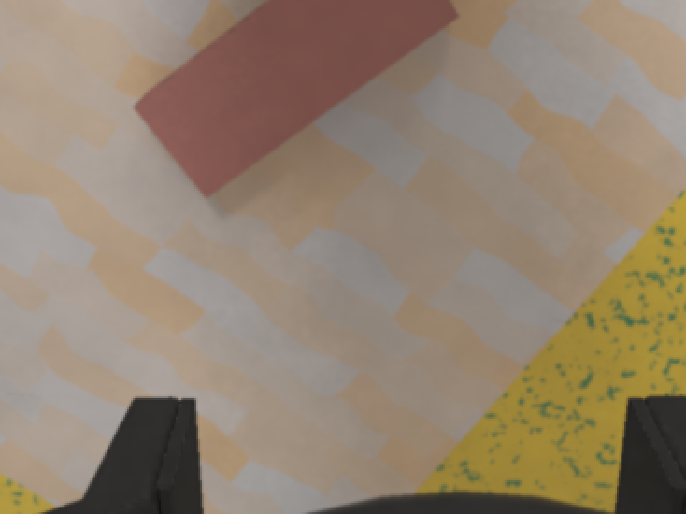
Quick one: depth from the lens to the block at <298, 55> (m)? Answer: 0.369 m
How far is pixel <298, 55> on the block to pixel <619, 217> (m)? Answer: 0.139 m
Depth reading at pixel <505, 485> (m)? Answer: 0.456 m
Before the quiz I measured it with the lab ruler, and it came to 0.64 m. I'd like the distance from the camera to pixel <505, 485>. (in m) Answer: 0.64 m
